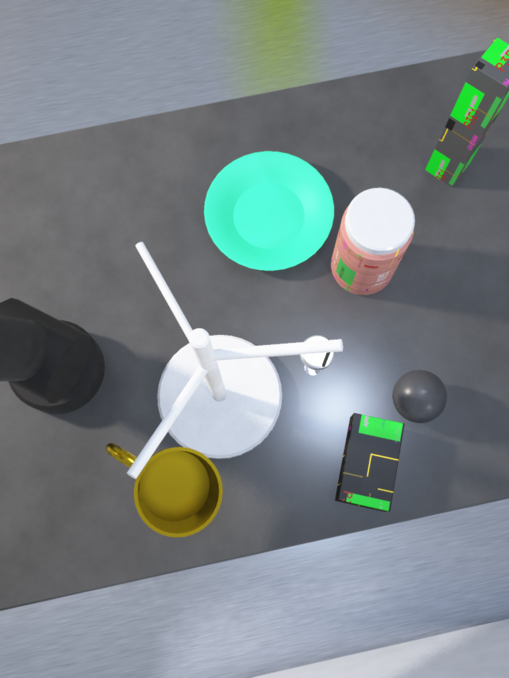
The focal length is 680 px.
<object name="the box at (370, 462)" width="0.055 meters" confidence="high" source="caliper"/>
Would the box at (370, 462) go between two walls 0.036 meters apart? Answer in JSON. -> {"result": false}
